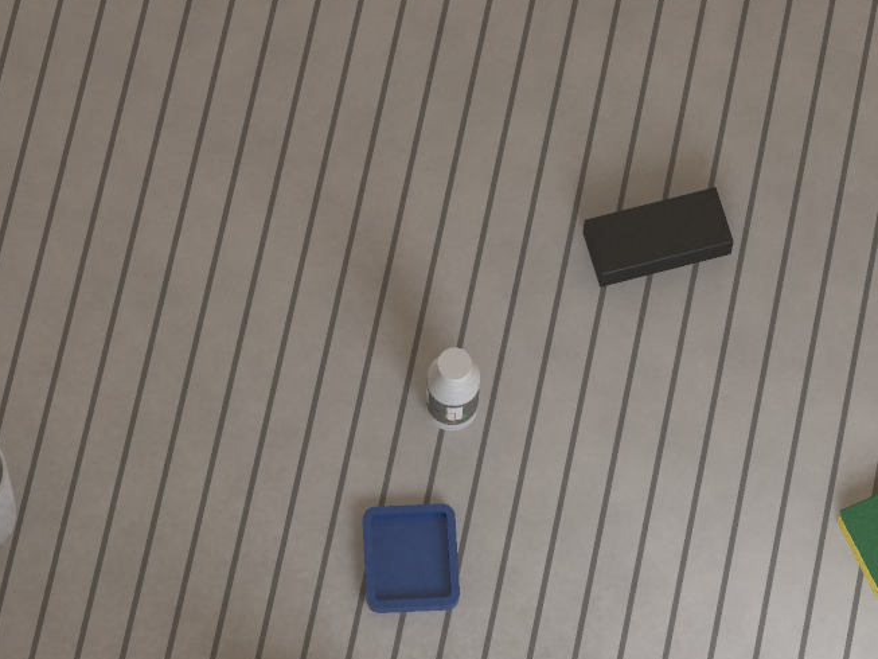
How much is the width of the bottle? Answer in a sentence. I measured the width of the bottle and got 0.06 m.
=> Measured across, the bottle comes to 0.06 m.
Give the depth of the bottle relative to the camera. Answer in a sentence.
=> Relative to the camera, the bottle sits at a depth of 4.59 m.
